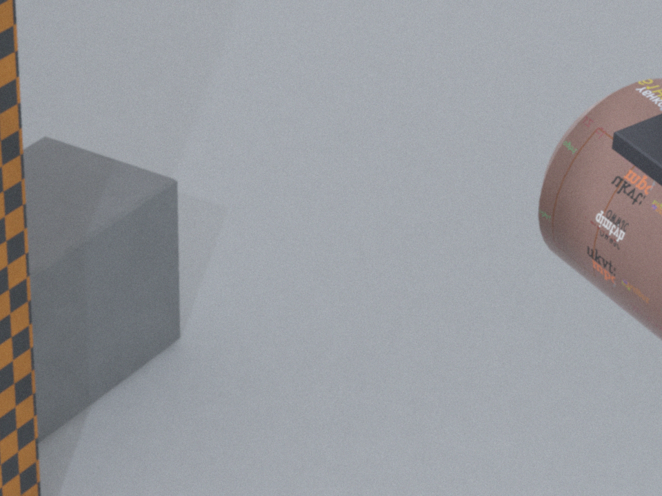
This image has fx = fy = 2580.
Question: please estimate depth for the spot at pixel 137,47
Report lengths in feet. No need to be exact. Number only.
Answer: 12

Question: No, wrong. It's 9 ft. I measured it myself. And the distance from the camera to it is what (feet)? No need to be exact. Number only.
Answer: 9

